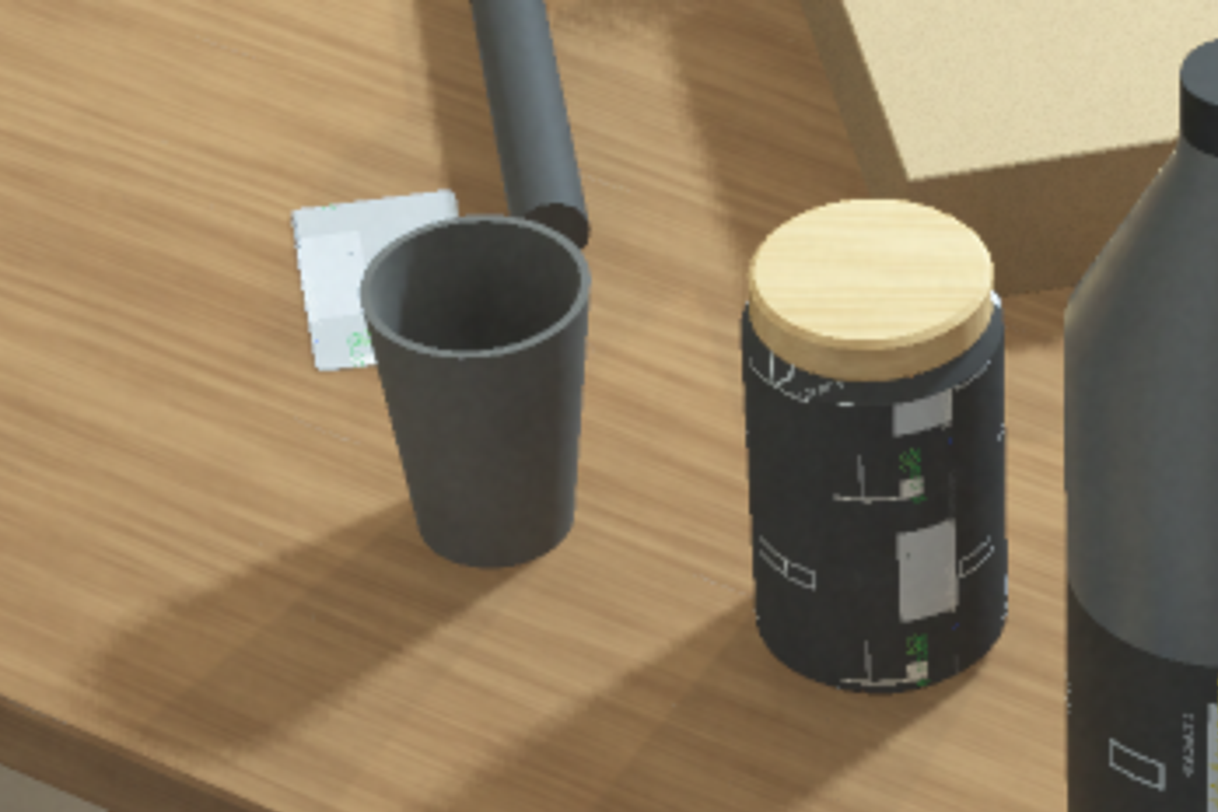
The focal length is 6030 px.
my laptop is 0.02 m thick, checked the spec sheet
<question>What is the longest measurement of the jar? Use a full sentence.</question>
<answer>The overall length of the jar works out to 0.14 m.</answer>
